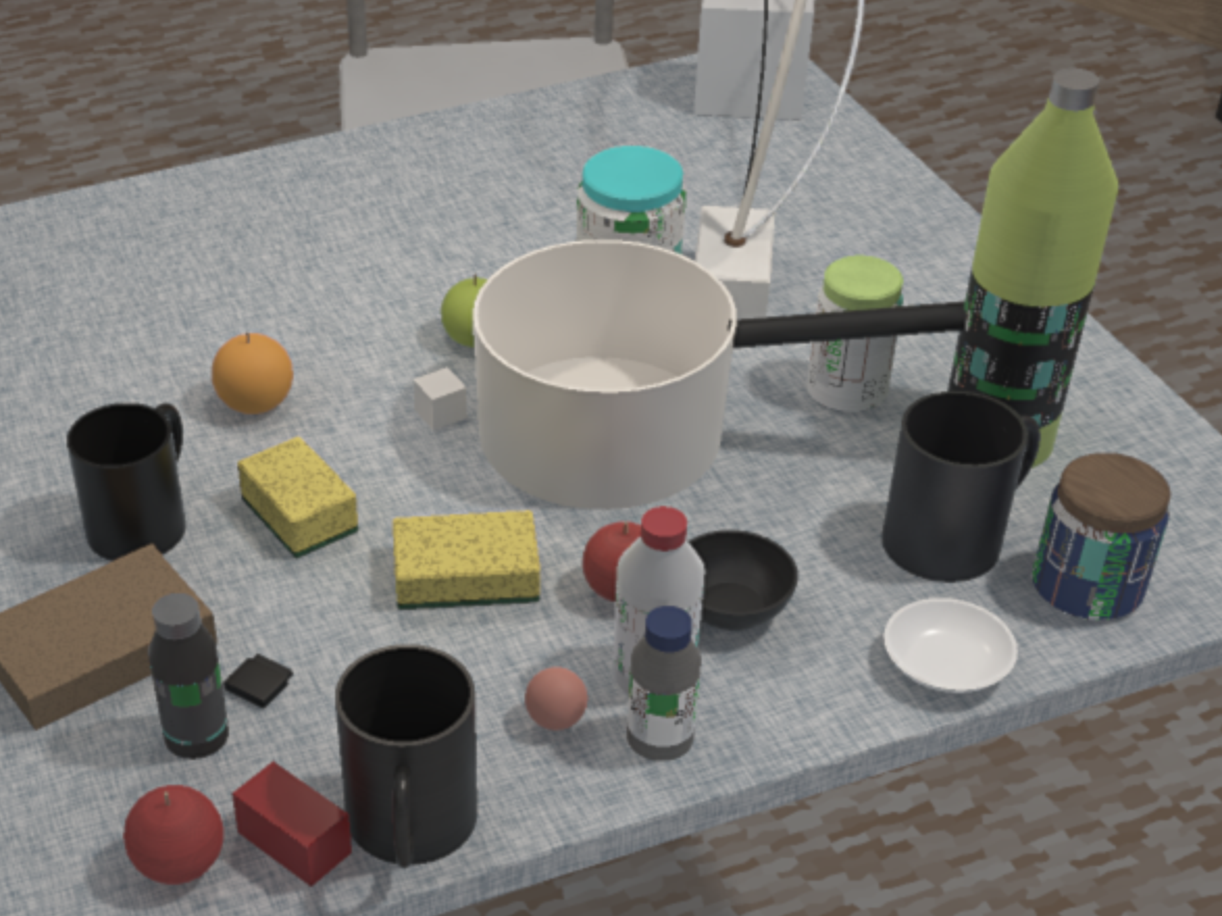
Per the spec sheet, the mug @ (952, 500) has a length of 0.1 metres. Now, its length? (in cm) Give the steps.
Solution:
True span = 10.0 cm, as given
No estimate is needed, so the answer is 10.0 cm.
